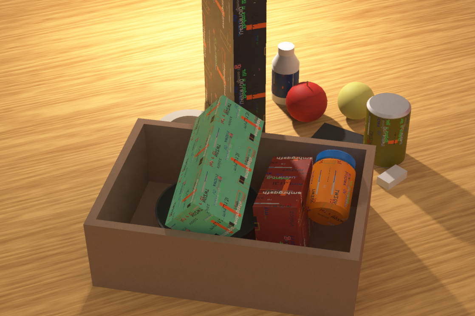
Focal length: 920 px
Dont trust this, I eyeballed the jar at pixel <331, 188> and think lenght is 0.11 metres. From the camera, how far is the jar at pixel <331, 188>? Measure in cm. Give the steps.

True size: about 11.0 cm
Edge pixels: (324, 224), (337, 150)
Apparent size = sqrt((337 - 324)^2 + (224 - 150)^2) = 75 px
Distance = focal length * true size / apparent size = 920 * 11.0 / 75 = 134.9 cm
